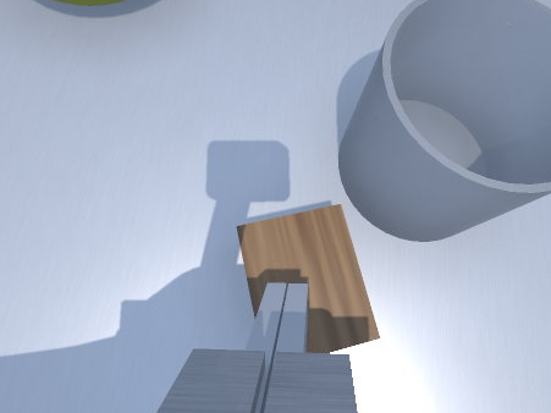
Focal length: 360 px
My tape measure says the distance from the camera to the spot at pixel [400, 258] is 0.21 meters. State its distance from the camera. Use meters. 0.21 meters
